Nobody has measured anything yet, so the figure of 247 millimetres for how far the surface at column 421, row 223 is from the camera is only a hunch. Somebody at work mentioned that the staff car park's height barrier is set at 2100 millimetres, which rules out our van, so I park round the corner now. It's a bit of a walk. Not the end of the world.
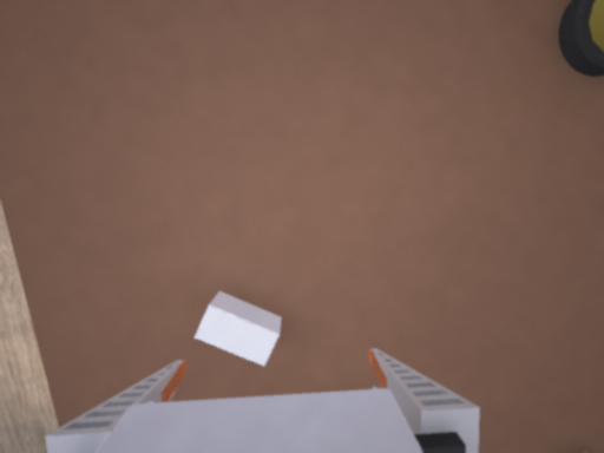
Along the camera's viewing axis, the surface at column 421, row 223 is 301 millimetres out.
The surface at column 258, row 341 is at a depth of 266 millimetres.
